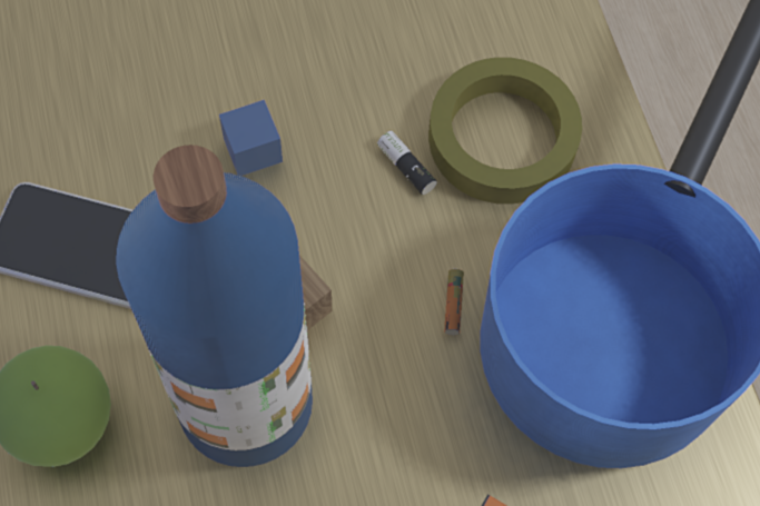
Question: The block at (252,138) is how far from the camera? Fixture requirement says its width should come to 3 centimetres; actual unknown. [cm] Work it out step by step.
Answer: True size ≈ 3.7 cm
Opposite edges: (226, 146), (276, 129)
Apparent size = √((276 - 226)² + (146 - 129)²) = 53 px
Focal length ≈ 1260 px
Depth = focal length · true size / apparent size = 1260 · 3.7 / 53 = 88.0 cm
